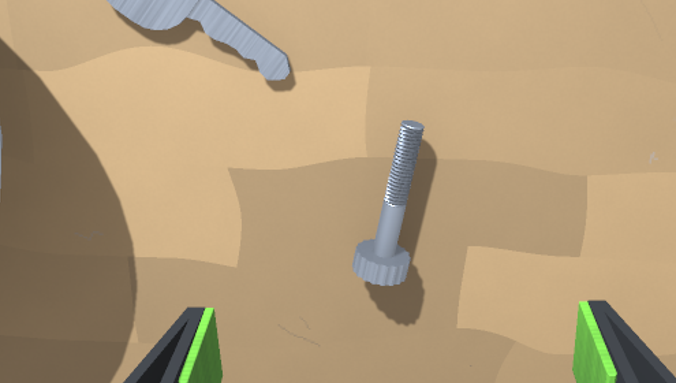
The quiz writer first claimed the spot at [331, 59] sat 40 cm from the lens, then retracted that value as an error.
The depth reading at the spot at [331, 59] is 18.6 cm.
